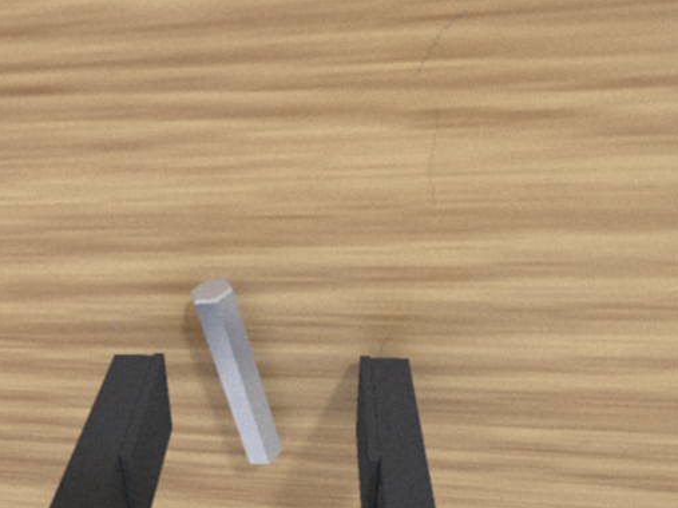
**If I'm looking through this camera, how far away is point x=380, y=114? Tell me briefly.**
The z-distance from the camera to point x=380, y=114 is 10.7 cm.

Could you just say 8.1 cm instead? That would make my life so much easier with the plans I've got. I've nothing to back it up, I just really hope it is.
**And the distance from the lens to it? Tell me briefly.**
The range from the camera to point x=380, y=114 is 10.7 cm.

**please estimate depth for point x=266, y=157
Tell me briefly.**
Point x=266, y=157 is at a depth of 11.4 cm.

